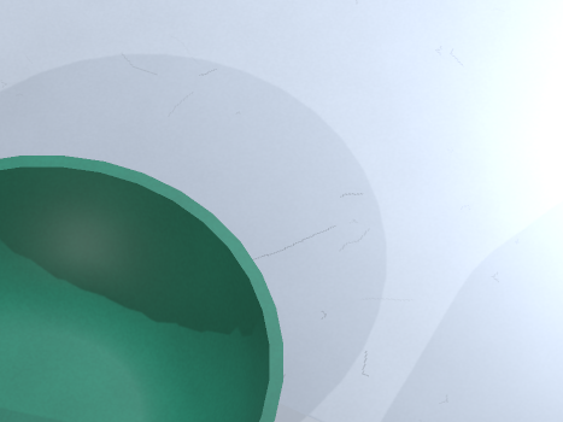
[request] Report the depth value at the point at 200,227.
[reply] In camera coordinates, the point at 200,227 has a depth of 116.4 cm.
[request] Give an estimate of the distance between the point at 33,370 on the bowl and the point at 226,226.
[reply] The segment joining the point at 33,370 on the bowl and the point at 226,226 has a length of 5.8 cm.
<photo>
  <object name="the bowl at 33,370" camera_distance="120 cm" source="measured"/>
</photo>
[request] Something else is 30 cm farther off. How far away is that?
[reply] That would be 150 cm.
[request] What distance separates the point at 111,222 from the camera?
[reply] The range from the camera to the point at 111,222 is 120.4 cm.
